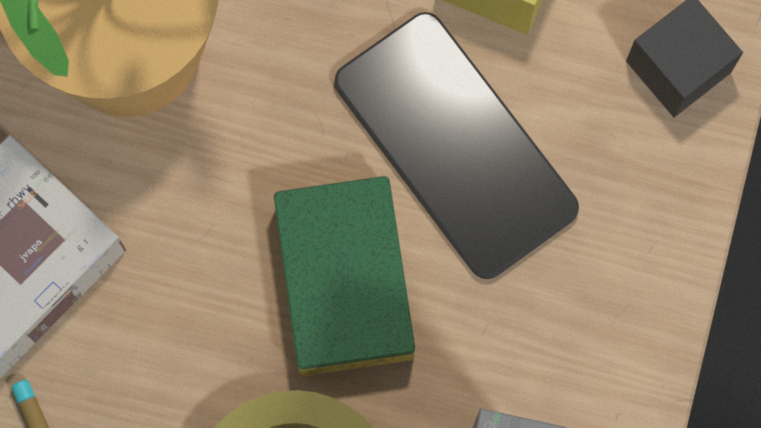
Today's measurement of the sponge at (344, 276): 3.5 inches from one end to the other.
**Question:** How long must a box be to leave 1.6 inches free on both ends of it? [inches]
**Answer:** 6.7 inches

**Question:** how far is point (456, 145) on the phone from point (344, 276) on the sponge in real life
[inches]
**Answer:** About 3.6 inches

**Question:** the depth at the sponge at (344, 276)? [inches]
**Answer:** About 41.1 inches

